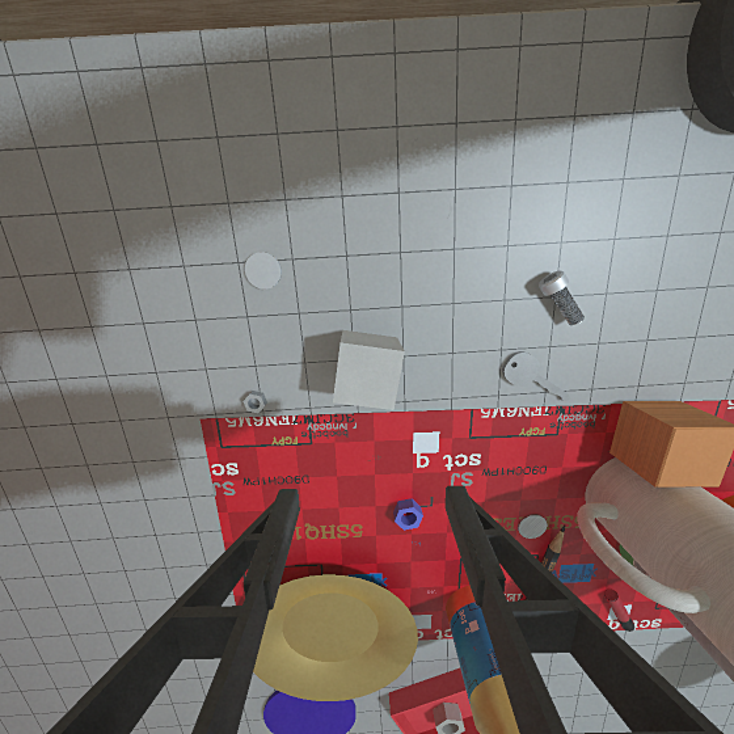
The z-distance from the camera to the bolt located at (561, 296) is 21 centimeters.
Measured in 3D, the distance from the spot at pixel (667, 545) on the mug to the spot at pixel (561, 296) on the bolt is 16 centimeters.
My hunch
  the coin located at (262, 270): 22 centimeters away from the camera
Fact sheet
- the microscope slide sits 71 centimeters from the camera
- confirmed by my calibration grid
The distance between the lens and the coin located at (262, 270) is 21 centimeters.
